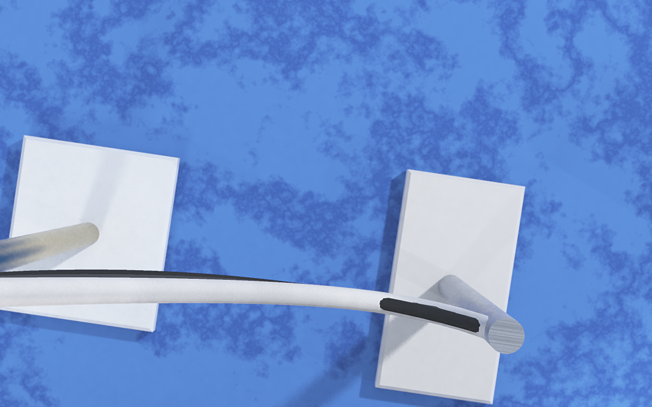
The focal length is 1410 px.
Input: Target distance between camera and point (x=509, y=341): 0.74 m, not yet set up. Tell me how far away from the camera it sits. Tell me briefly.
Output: About 0.564 m from the camera.
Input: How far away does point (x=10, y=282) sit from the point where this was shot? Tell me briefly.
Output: Maybe 0.456 m.
